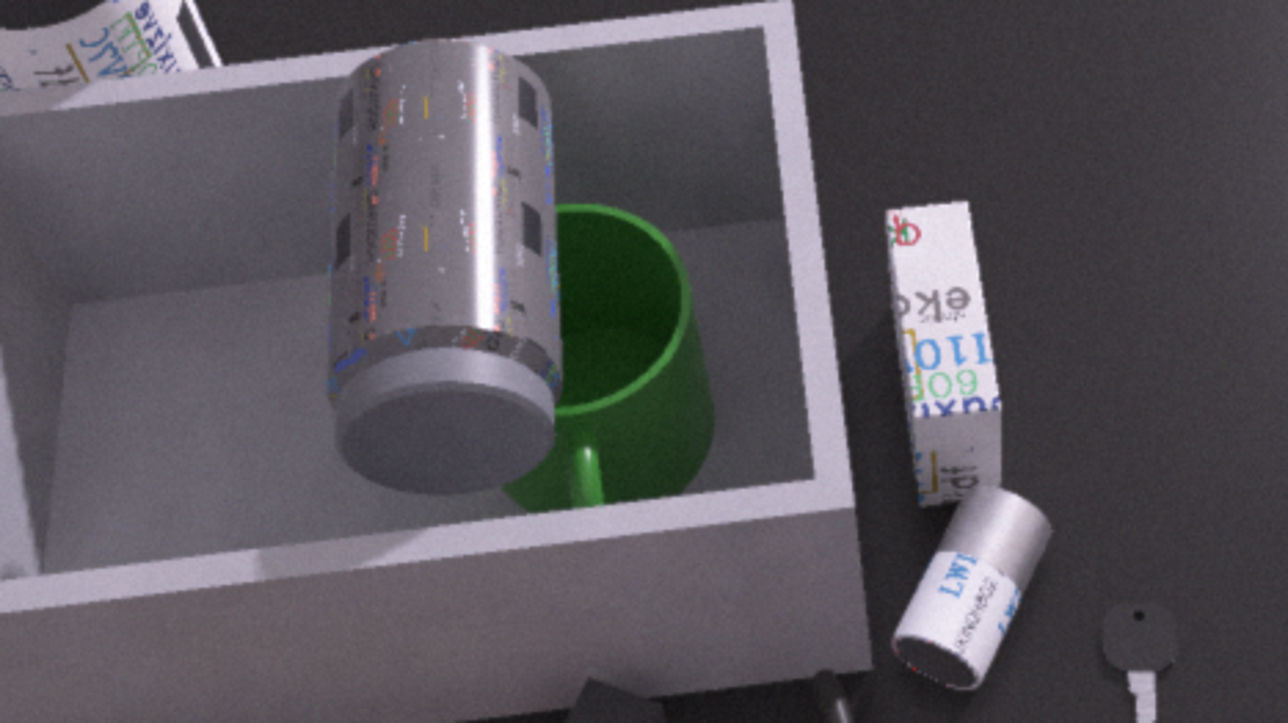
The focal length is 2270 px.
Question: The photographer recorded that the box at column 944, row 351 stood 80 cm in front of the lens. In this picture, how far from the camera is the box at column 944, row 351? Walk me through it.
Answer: Distance from the camera ≈ 80.0 cm (your figure)
No estimate is needed, so the answer is 80.0 cm.
